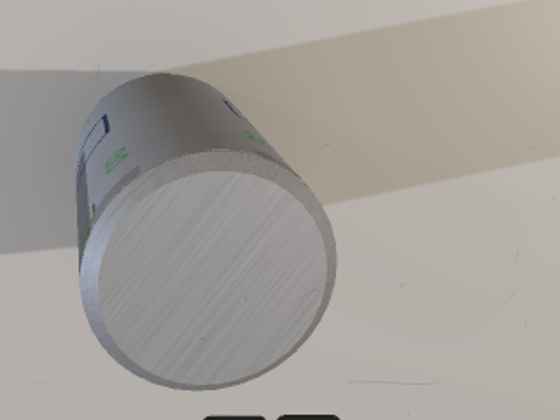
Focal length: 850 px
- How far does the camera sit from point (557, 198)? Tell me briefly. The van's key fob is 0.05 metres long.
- 0.377 metres or so.
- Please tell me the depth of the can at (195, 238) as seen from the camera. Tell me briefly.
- 0.212 metres from the camera.
